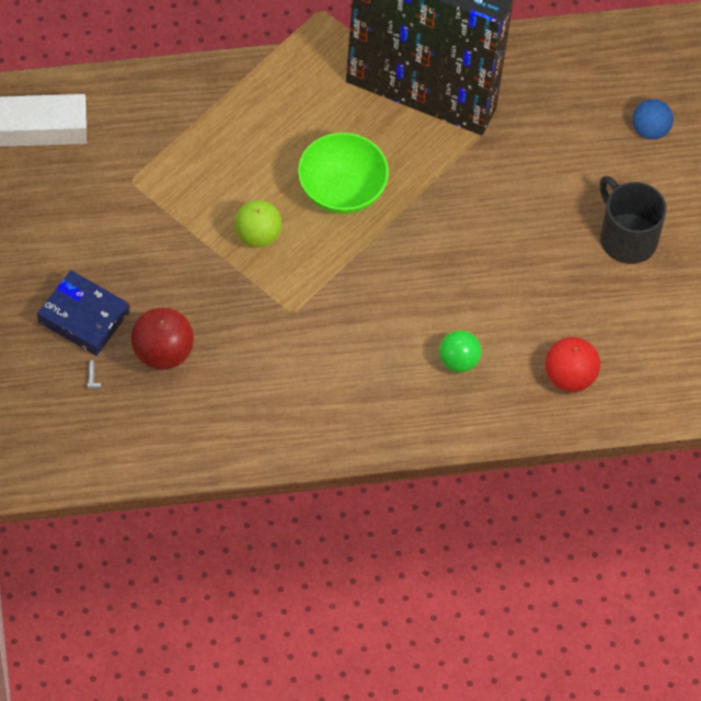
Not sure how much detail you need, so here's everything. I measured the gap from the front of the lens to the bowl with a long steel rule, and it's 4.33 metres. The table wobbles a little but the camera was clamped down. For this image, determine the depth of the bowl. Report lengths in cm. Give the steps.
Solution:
Depth = 433.0 cm, as given
Answer: 433.0 cm
